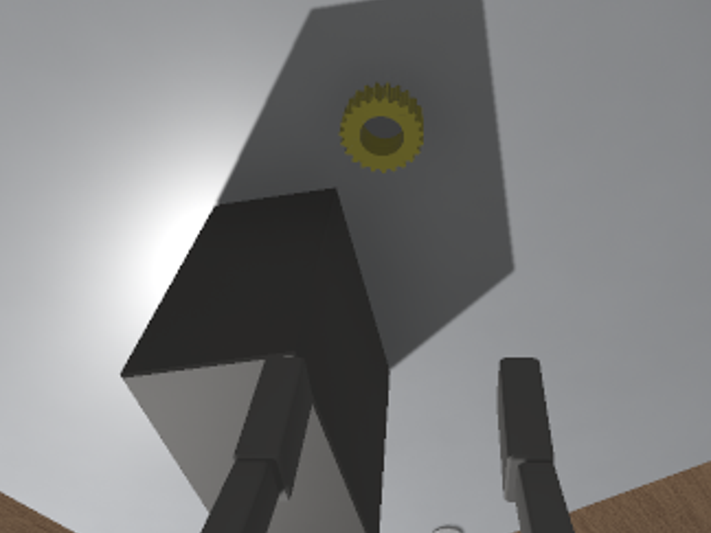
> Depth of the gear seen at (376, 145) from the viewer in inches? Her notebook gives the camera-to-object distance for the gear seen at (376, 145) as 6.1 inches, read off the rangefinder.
6.1 inches
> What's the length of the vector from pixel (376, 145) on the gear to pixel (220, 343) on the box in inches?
~2.5 inches
